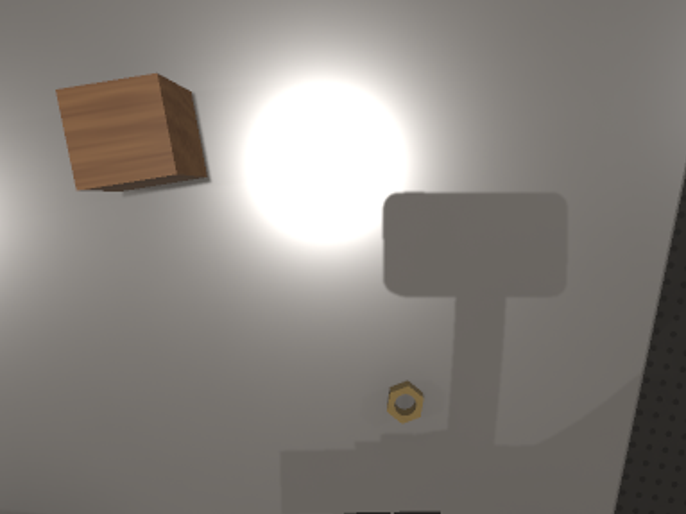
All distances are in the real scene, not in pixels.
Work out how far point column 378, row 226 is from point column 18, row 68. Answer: roughly 144 millimeters
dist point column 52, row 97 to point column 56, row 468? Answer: I get 141 millimeters.
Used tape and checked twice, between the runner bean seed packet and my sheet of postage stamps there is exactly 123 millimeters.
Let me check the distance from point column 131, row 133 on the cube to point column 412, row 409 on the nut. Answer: Just about 138 millimeters.
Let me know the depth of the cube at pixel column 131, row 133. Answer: I'd say 184 millimeters.
